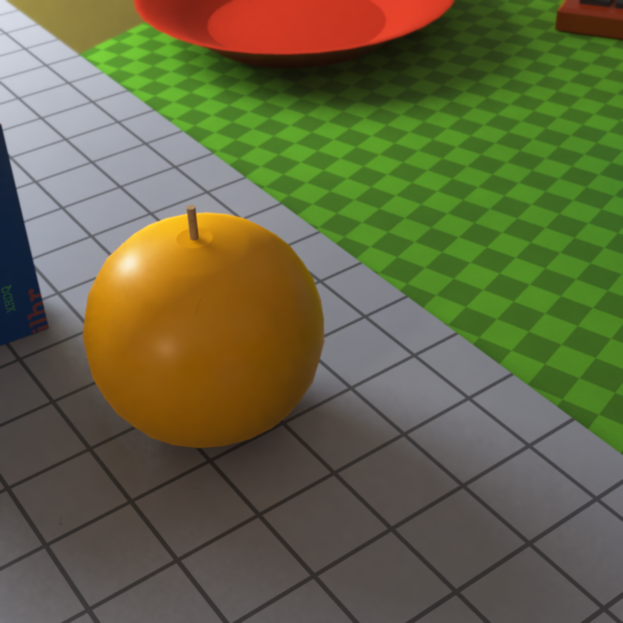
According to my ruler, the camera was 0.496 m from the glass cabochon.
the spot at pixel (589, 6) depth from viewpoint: 0.559 m
